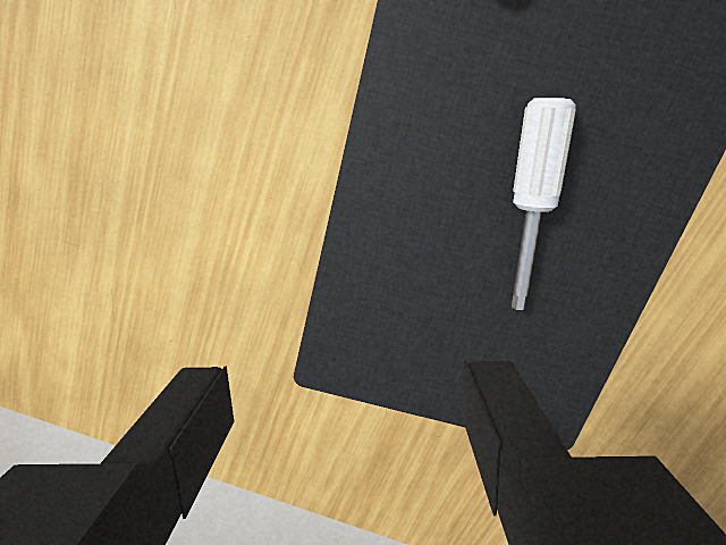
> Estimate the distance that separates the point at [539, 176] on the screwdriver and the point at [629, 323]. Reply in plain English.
The direct distance between the point at [539, 176] on the screwdriver and the point at [629, 323] works out to 13.5 centimetres.
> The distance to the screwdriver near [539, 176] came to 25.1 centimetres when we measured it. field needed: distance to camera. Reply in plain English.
The depth at the screwdriver near [539, 176] is 25.1 centimetres.
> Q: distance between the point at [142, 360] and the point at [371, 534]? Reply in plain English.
Measured point to point, the point at [142, 360] and the point at [371, 534] are 140.1 centimetres apart.
